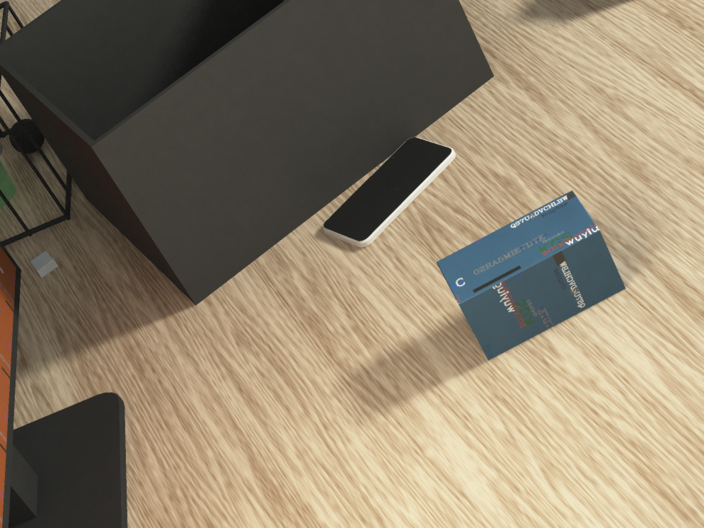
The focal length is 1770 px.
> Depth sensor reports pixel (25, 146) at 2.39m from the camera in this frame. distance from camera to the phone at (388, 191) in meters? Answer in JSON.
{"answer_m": 2.01}
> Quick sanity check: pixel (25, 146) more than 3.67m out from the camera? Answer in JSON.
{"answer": false}
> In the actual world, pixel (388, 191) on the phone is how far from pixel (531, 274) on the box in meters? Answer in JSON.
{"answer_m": 0.34}
